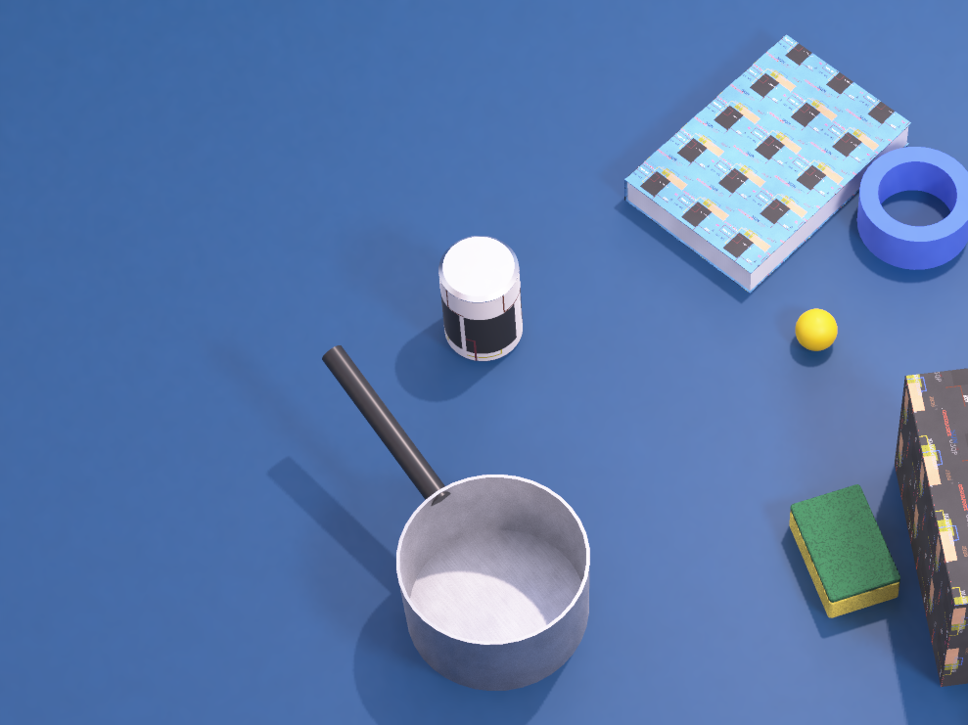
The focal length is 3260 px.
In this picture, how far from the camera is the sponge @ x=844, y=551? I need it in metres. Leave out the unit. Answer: 2.93
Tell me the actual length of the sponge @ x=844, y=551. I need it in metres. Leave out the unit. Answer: 0.11
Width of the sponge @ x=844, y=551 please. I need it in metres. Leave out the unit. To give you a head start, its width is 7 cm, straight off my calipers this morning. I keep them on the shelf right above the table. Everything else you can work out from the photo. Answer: 0.07
